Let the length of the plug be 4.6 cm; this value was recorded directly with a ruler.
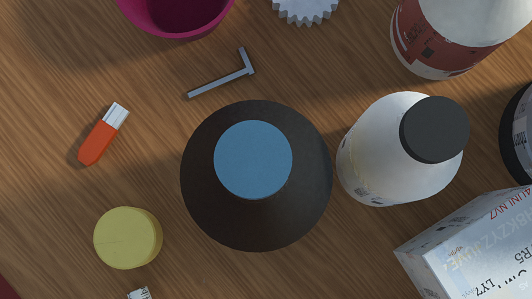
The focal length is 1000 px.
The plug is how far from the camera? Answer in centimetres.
The range from the camera to the plug is 67.1 cm.
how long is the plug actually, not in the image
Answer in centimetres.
The span of the plug along its longest direction is 4.6 cm.
